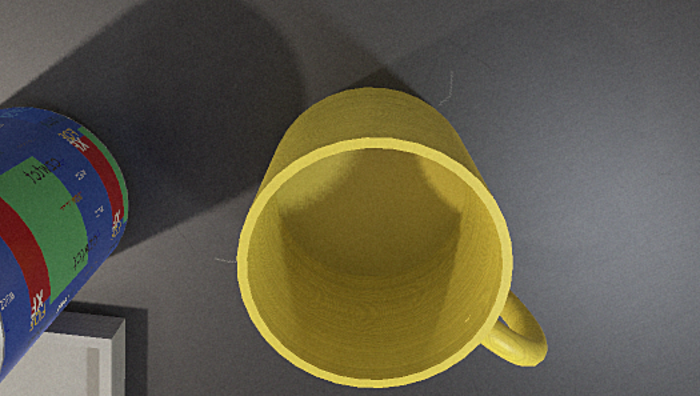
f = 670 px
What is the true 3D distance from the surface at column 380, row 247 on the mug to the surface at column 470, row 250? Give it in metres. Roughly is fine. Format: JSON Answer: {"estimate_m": 0.05}
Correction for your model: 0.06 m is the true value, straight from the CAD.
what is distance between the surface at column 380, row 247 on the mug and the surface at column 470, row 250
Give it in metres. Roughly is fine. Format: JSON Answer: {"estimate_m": 0.06}
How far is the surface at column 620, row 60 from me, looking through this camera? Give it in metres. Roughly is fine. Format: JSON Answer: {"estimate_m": 0.34}
